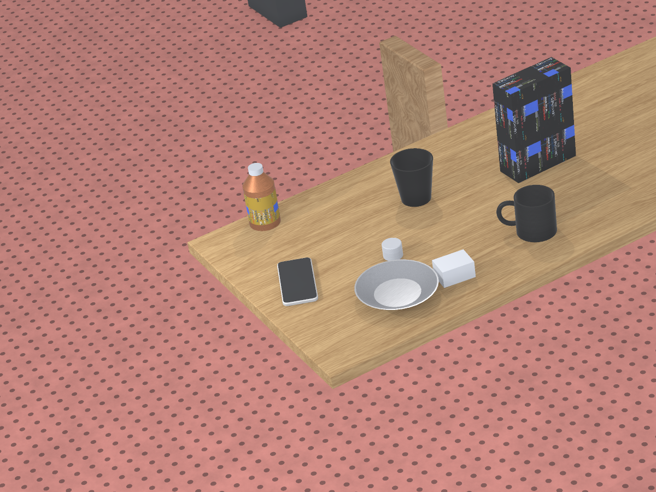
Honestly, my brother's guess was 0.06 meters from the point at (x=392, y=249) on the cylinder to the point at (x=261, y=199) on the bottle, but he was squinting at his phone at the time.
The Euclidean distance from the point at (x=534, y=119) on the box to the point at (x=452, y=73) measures 2.38 meters.
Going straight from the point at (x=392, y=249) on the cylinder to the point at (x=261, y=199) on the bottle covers 0.31 meters.
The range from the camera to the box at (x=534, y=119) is 3.66 meters.
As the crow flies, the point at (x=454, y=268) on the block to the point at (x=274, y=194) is 0.45 meters.
